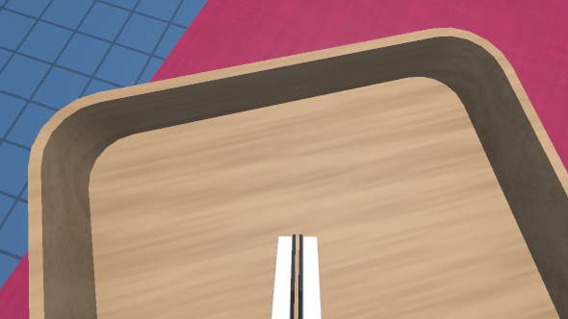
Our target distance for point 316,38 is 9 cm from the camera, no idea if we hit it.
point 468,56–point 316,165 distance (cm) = 9
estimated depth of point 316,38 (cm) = 20
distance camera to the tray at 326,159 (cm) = 18
